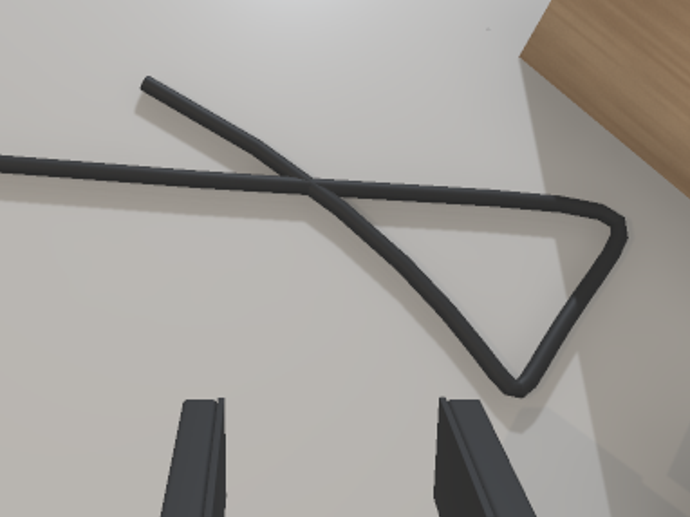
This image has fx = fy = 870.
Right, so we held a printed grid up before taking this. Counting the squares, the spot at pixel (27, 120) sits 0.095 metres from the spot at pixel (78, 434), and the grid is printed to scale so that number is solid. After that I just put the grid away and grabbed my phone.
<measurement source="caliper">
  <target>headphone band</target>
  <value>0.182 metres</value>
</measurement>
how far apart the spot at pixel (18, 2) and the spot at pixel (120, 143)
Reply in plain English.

Straight line: 0.062 metres.

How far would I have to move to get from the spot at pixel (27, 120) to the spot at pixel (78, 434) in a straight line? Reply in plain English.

I'll go with the given 0.095 metres.

